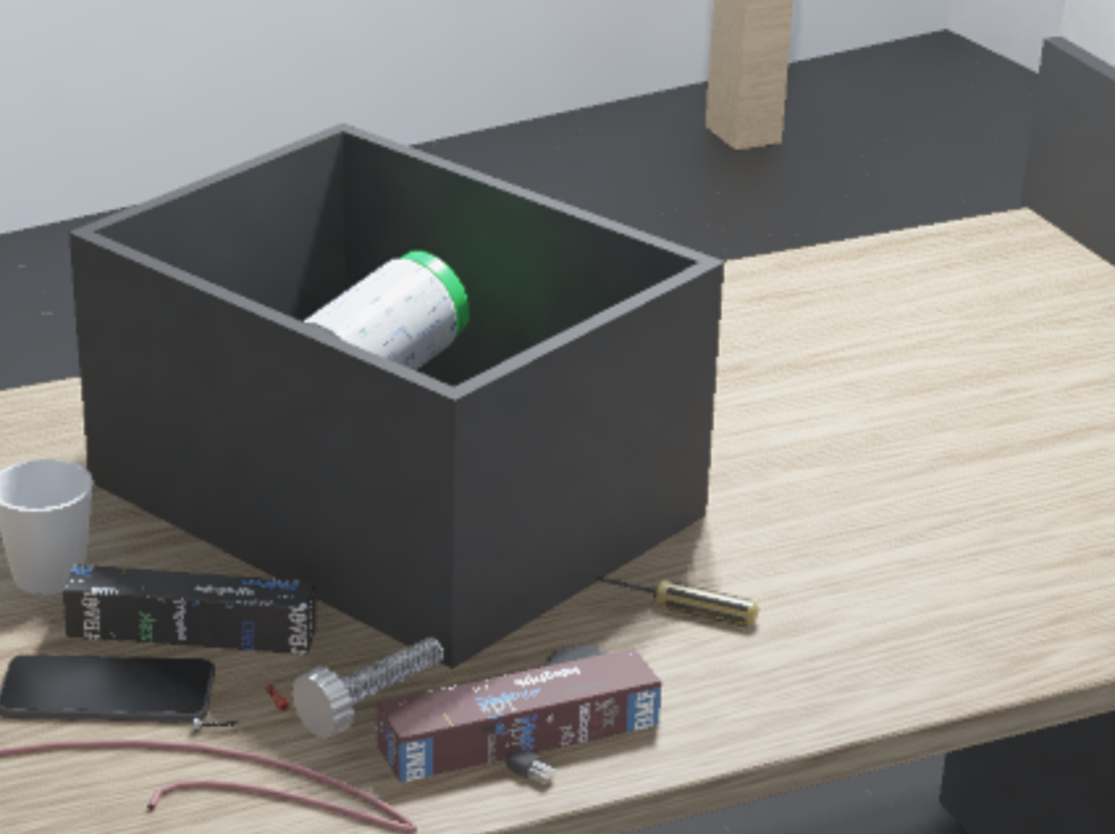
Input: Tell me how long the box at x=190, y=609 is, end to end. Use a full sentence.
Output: The overall length of the box at x=190, y=609 works out to 19 centimeters.
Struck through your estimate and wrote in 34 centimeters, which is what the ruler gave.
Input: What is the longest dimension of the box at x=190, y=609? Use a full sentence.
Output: The overall length of the box at x=190, y=609 works out to 34 centimeters.
